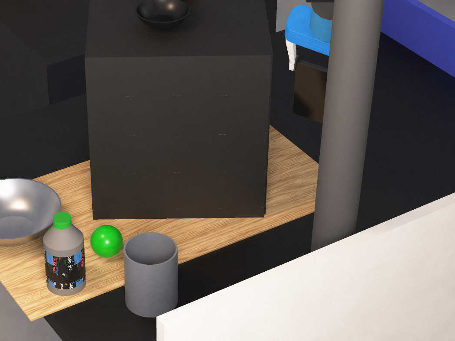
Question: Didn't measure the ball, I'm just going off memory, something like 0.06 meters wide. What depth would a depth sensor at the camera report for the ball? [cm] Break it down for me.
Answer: True size ≈ 5.6 cm
Edge pixels: (90, 241), (122, 241)
Size in pixels = 122 - 90 = 32 px
Focal length ≈ 1260 px
Distance from the camera = focal length * true size / size in pixels = 1260 * 5.6 / 32 = 220.5 cm
